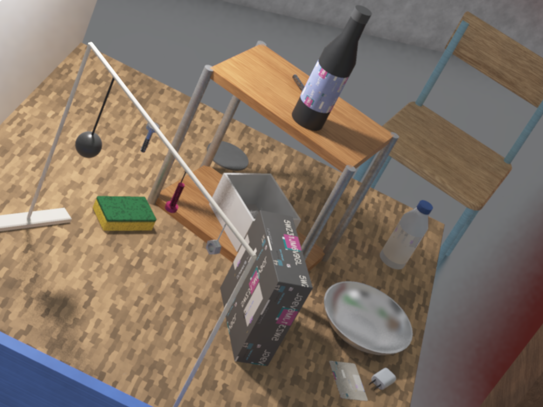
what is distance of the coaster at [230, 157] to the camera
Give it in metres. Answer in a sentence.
The coaster at [230, 157] sits about 2.3 metres away.

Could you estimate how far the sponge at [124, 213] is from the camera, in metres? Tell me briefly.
Roughly 2 metres.

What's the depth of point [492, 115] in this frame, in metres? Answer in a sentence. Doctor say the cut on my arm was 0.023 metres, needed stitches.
Point [492, 115] sits about 5.3 metres away.

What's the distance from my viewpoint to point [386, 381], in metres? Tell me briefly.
Approximately 2 metres.

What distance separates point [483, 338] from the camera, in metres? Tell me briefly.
Estimated at 3.9 metres.

